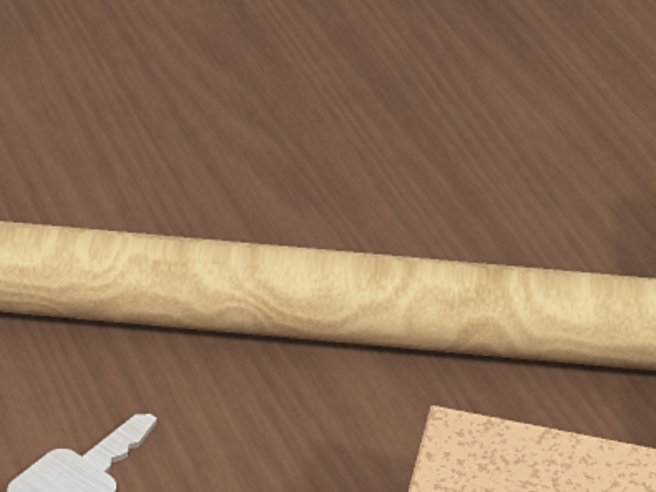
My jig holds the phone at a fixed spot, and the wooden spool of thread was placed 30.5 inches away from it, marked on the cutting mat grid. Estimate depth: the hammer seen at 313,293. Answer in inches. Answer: 22.1 inches
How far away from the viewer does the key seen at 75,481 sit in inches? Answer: 20.9 inches
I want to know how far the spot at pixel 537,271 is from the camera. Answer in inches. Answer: 22.4 inches
